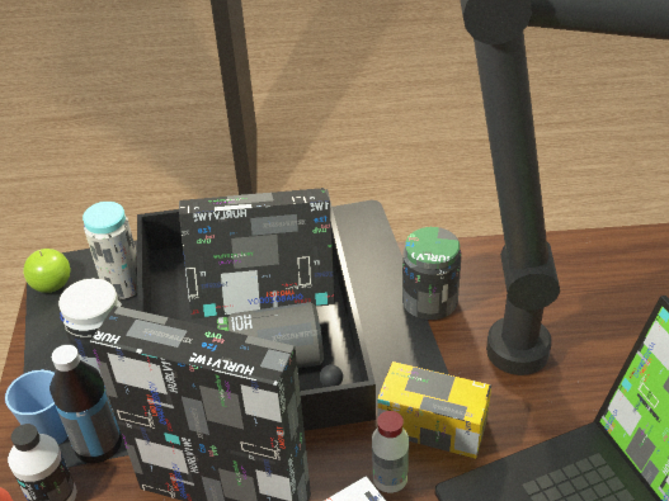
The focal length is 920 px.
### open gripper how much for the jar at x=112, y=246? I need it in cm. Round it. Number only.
6

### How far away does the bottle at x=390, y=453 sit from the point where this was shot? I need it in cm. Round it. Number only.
108

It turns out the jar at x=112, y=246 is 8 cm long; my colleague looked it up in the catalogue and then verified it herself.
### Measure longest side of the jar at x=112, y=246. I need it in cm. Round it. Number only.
8

